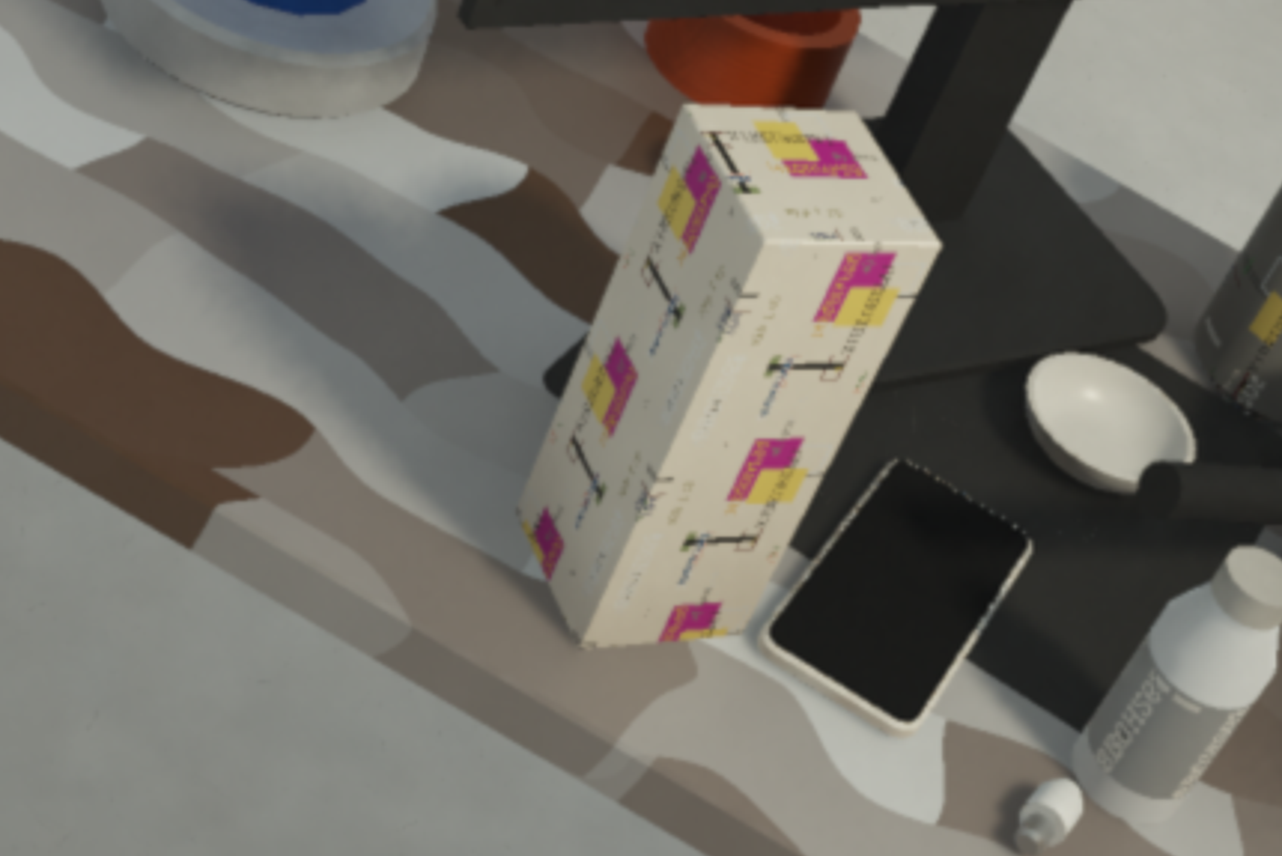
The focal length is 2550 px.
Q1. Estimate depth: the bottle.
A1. approx. 37.2 inches

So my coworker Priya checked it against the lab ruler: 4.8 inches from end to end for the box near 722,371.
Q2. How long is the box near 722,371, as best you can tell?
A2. 4.8 inches

